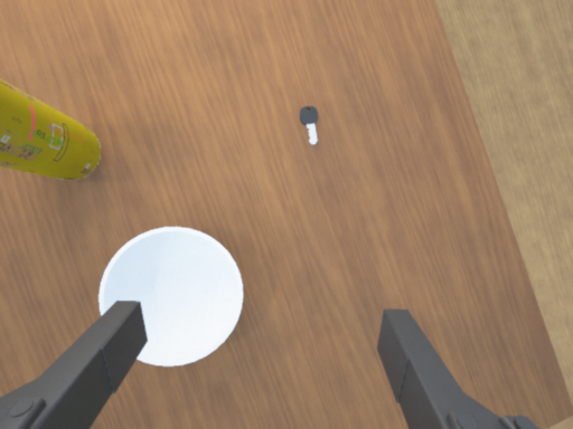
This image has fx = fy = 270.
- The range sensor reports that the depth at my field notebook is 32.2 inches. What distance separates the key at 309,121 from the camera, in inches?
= 10.7
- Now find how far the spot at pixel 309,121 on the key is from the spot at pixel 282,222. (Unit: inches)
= 4.1
